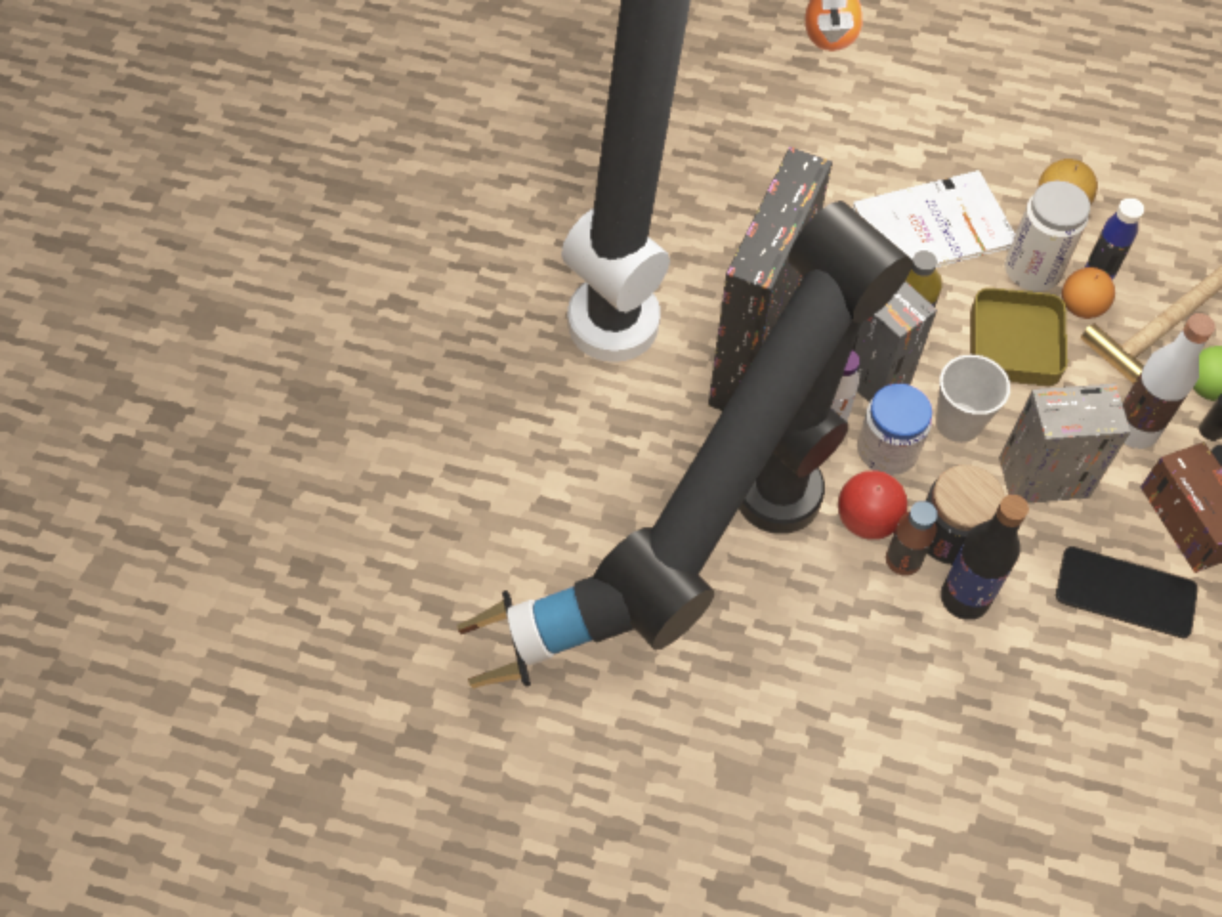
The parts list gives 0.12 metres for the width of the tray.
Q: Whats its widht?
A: 0.12 metres
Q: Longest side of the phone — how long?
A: 0.15 metres
